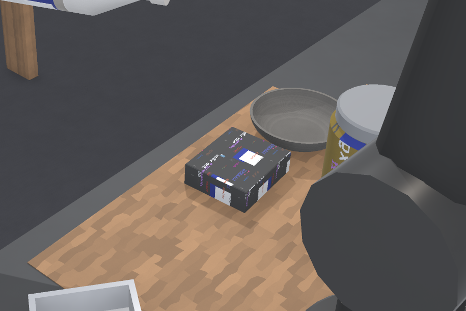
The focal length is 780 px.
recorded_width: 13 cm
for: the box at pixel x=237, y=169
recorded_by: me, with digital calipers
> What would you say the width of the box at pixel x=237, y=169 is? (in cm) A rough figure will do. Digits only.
13
